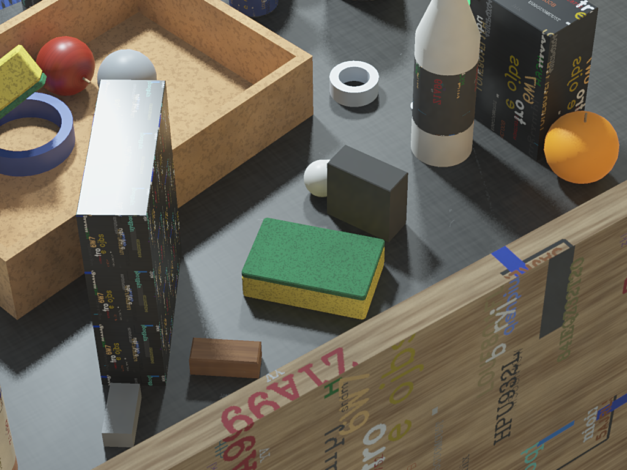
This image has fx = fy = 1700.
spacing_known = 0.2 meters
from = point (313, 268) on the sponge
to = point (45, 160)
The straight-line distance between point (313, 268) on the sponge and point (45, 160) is 0.2 meters.
